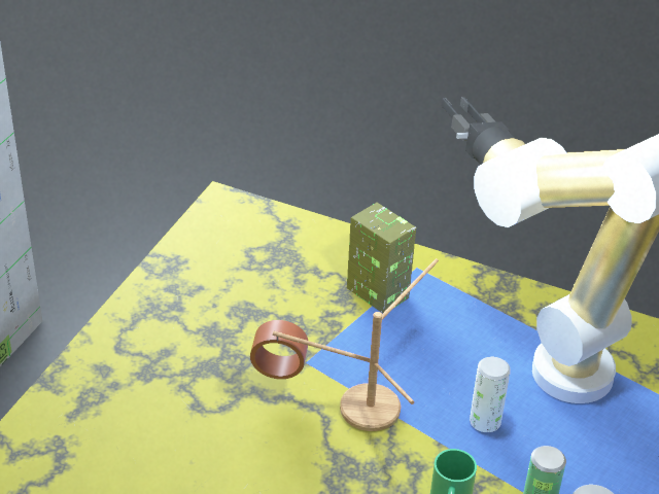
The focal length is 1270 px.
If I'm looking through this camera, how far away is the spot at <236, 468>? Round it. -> 2 m, roughly.
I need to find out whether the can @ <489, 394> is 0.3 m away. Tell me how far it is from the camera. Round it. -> Roughly 2.1 m.
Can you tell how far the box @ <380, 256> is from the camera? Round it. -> The depth is 2.3 m.
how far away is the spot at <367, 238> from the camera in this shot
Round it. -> 2.3 m or so.
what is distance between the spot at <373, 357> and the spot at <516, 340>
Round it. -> It comes to 0.4 m.
